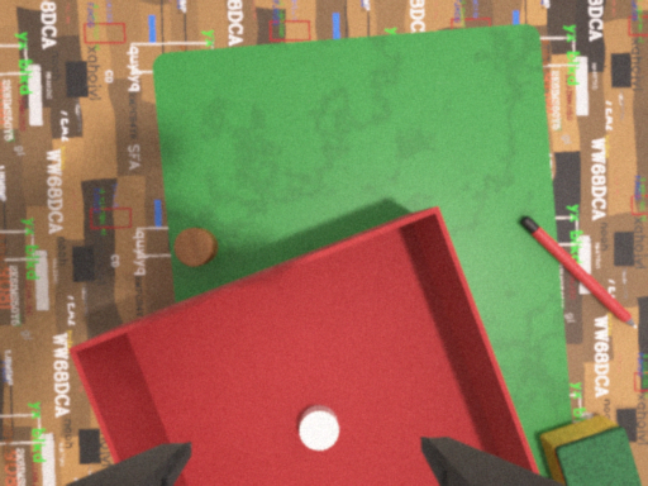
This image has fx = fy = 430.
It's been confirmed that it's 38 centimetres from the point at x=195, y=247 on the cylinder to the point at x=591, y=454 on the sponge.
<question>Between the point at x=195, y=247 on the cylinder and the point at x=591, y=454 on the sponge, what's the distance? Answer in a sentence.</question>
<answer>It's 38 centimetres, as stated.</answer>
